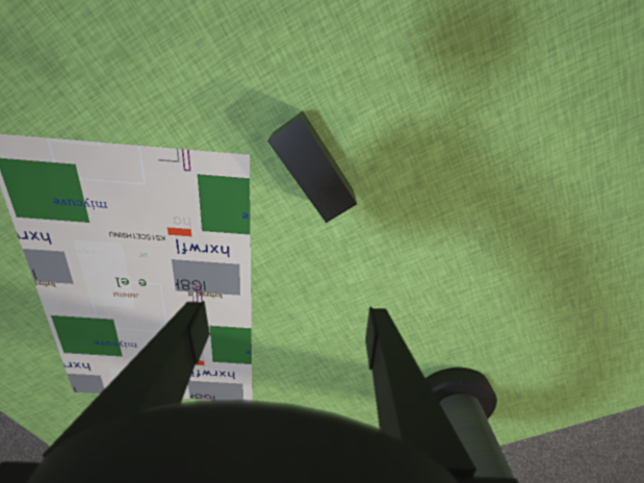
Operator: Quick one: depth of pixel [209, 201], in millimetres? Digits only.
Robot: 297
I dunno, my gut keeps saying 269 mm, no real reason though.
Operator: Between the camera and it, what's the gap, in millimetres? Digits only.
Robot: 297
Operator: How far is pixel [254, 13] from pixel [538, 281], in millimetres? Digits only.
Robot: 337
